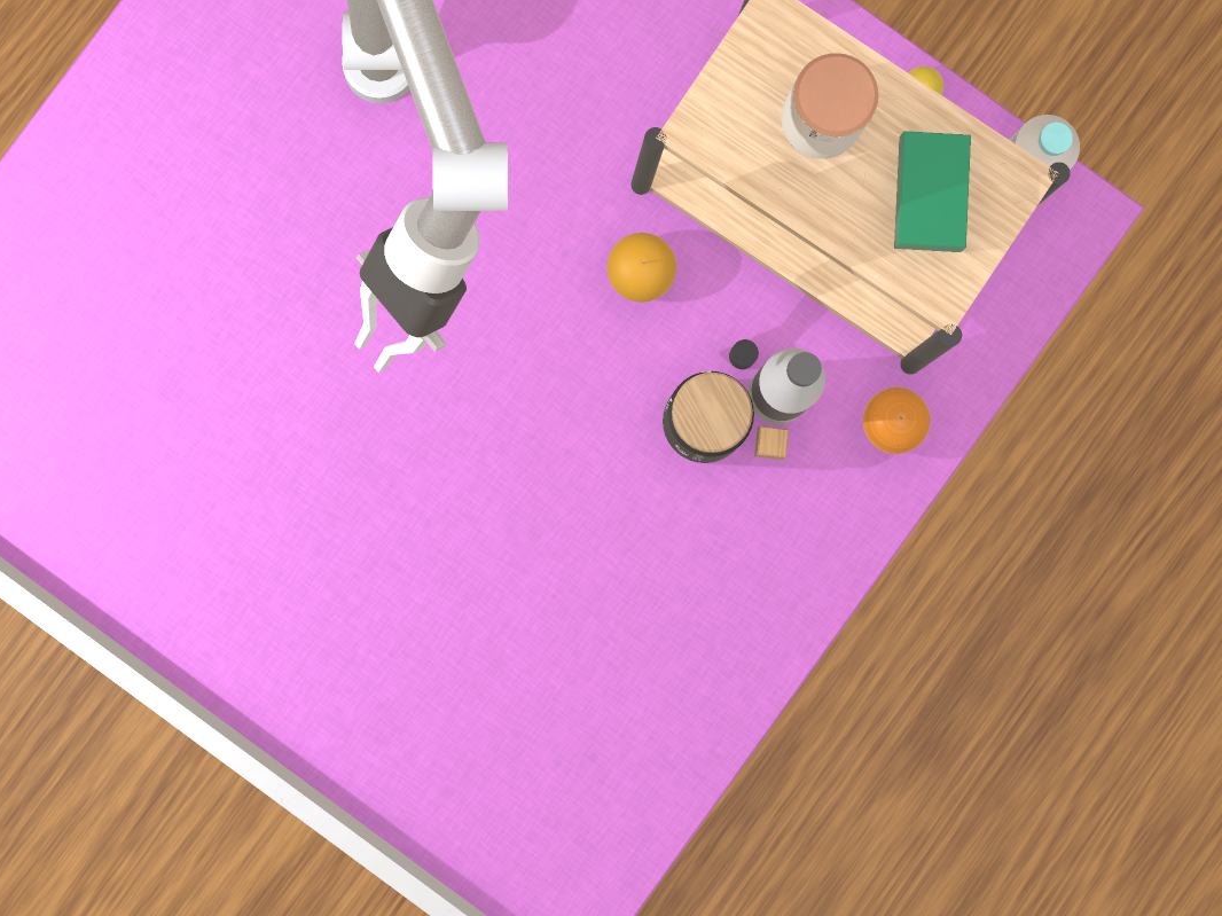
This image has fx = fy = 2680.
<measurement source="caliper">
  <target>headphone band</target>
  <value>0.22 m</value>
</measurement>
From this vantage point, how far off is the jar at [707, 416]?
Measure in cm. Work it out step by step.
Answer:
Real size ≈ 8.9 cm
Edges: (674, 450), (740, 384)
Size in pixels = sqrt((740 - 674)^2 + (450 - 384)^2) = 93 px
Distance from the camera = focal length * real size / size in pixels = 2680 * 8.9 / 93 = 256.5 cm
